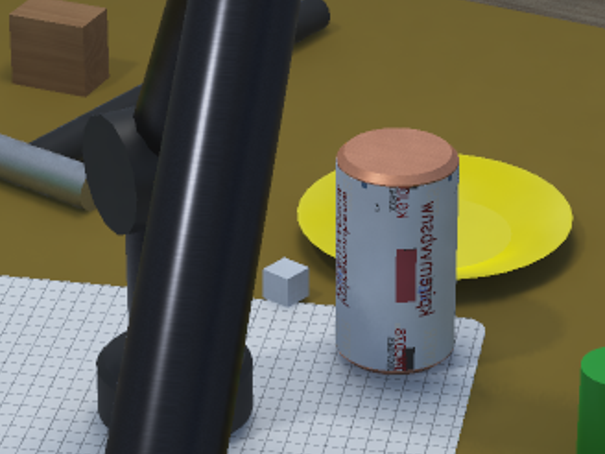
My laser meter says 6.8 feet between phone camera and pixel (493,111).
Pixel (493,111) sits 6.8 feet from the camera.
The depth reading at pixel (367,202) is 5.5 feet.
